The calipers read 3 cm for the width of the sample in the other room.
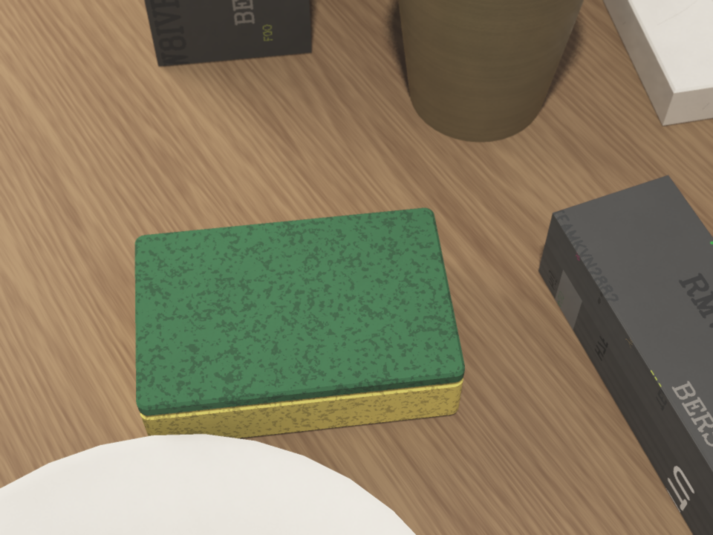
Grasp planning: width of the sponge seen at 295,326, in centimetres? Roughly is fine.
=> Width-wise, the sponge seen at 295,326 comes in at 7 cm.
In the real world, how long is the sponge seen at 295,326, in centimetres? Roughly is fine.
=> The true length of the sponge seen at 295,326, not its pixel size, is 11 cm.
